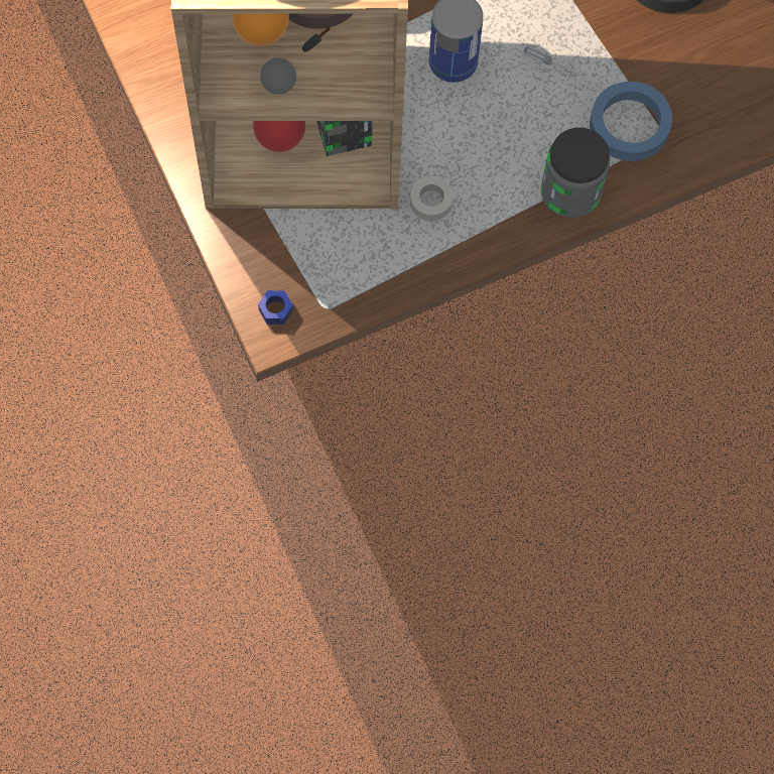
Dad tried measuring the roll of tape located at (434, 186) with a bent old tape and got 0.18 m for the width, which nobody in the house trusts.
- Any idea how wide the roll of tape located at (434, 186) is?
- 0.05 m
